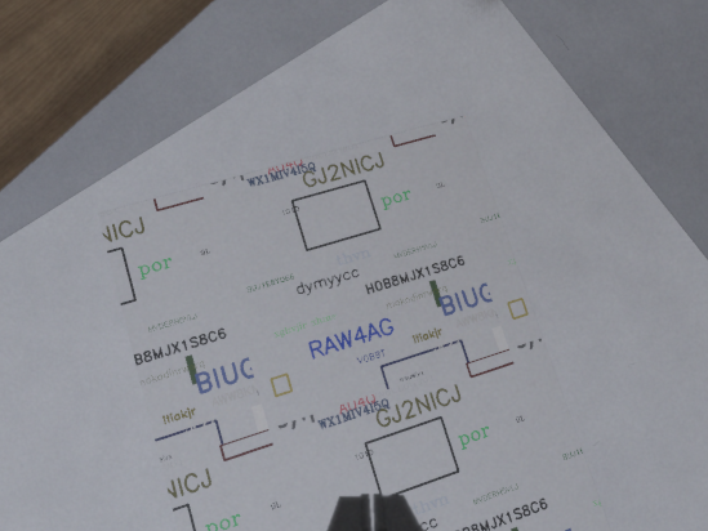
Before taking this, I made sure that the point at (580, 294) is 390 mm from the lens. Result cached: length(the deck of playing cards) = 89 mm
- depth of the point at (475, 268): 386 mm
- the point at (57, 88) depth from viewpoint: 1499 mm
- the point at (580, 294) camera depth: 390 mm
